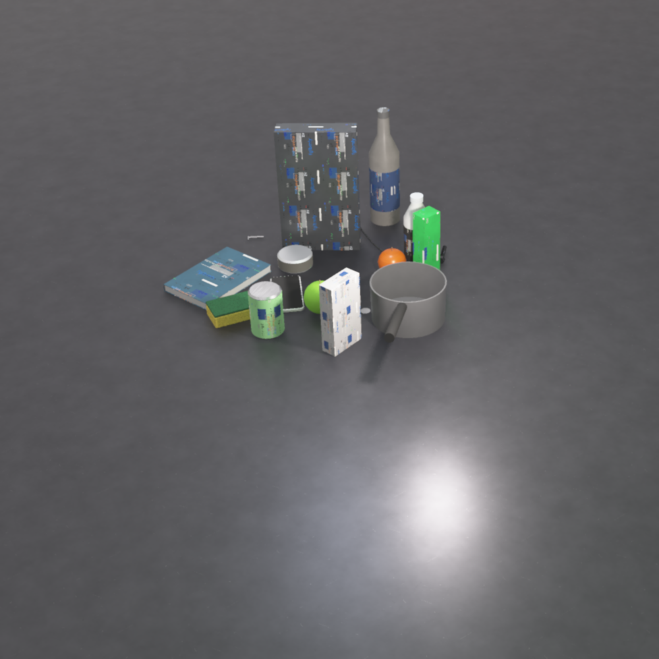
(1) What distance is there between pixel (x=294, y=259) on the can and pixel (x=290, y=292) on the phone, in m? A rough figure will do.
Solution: Approx. 0.1 m
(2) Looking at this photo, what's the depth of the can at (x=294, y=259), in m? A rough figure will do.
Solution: Approx. 2.9 m
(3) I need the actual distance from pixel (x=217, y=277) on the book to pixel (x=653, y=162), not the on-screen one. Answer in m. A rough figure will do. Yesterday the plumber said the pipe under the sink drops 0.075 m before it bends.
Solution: Approx. 1.3 m
